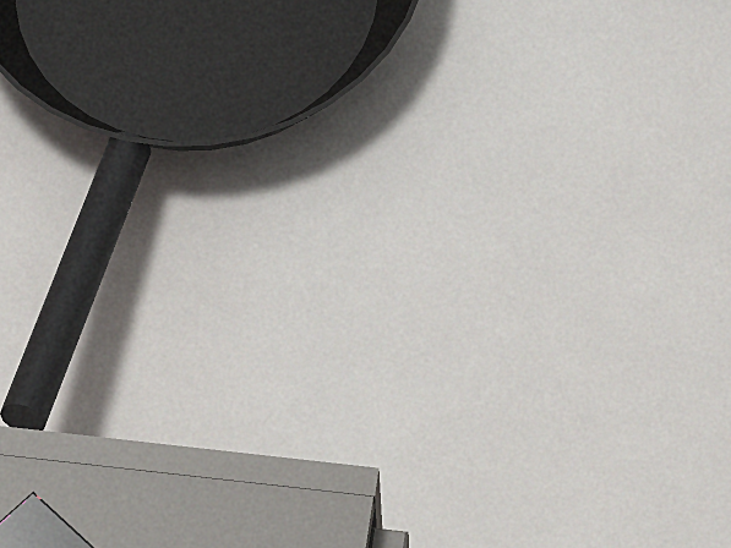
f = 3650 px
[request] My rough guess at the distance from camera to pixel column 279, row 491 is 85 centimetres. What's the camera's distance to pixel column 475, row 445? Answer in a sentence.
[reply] The depth of pixel column 475, row 445 is 174.3 centimetres.
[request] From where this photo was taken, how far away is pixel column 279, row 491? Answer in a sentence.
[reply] The camera depth at pixel column 279, row 491 is 119.2 centimetres.
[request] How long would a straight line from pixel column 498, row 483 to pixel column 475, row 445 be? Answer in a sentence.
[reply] Going straight from pixel column 498, row 483 to pixel column 475, row 445 covers 2.3 centimetres.
